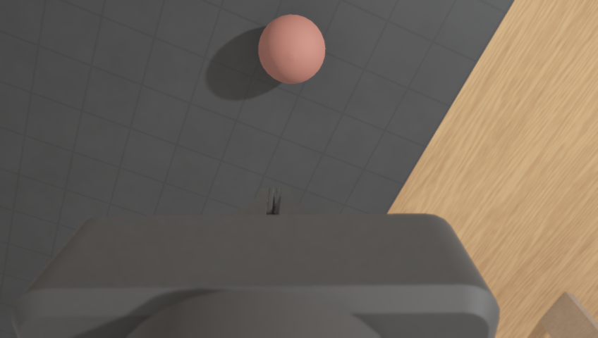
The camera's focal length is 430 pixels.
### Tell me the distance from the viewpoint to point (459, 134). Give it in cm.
approx. 152.8 centimeters

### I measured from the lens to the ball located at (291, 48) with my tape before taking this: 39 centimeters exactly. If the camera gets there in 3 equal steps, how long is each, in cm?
13 centimeters

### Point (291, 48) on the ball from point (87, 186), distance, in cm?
approx. 31.3 centimeters

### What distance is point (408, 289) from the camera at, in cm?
approx. 9.3 centimeters

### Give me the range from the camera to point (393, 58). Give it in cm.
approx. 46.1 centimeters

